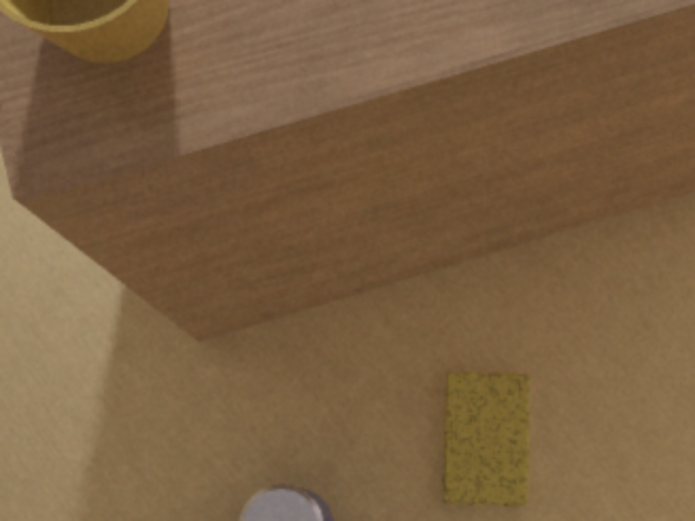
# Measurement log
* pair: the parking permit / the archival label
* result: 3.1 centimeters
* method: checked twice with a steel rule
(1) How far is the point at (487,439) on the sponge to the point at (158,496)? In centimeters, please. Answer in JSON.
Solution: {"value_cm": 28.8}
